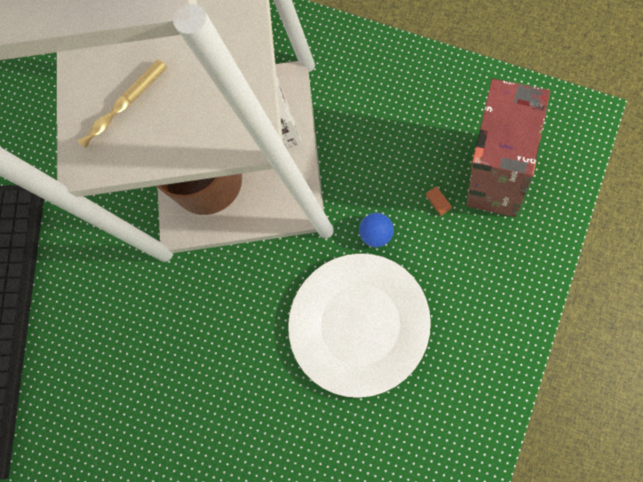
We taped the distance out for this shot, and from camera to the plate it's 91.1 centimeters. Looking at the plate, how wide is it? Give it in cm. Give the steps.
Distance from the camera ≈ 91.1 cm (from the question)
Endpoints: (308, 376), (409, 275)
Span in pixels = √((409 - 308)² + (376 - 275)²) = 143 px
Focal length ≈ 750 px
Physical span = distance from the camera · span in pixels / focal length = 91.1 · 143 / 750 = 17.4 cm
